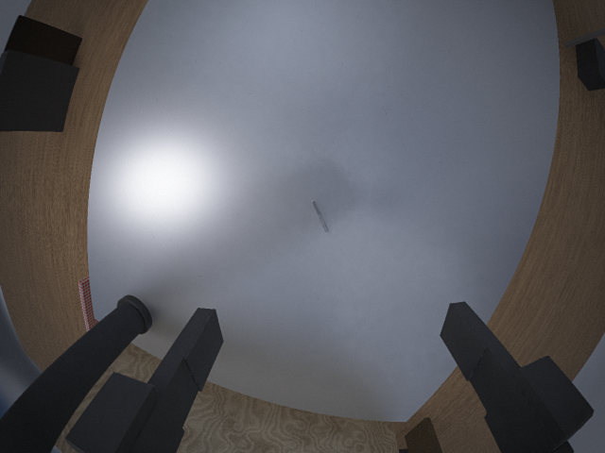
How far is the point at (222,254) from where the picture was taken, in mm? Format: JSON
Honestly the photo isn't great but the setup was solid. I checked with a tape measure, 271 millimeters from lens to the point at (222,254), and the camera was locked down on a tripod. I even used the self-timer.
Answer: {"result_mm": 271}
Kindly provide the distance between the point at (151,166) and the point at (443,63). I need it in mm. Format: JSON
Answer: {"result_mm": 365}
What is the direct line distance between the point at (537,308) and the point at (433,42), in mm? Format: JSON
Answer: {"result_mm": 1467}
